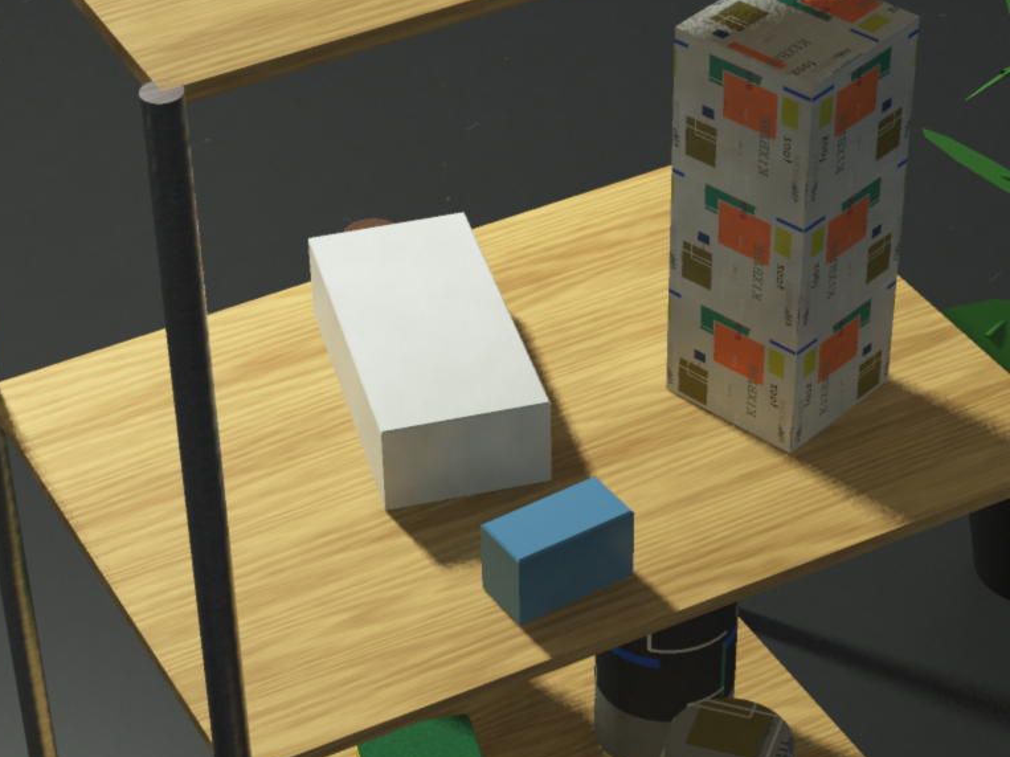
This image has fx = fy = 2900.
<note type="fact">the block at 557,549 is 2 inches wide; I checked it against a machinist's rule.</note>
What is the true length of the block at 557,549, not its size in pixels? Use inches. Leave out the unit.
3.1
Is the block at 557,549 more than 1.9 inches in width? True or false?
True
